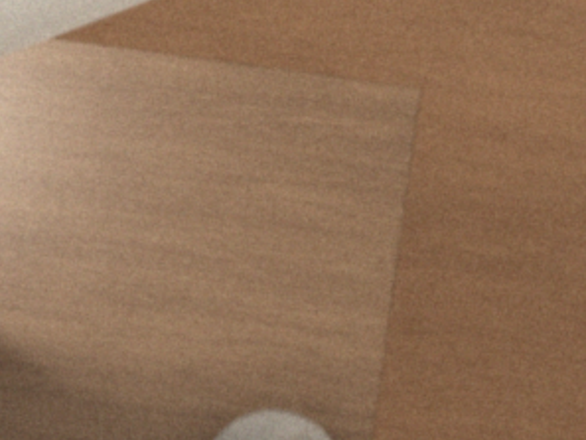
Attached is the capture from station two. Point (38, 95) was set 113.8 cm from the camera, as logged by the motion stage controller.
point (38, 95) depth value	113.8 cm.
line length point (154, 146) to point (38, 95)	9.3 cm.
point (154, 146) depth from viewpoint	113.8 cm.
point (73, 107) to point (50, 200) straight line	7 cm.
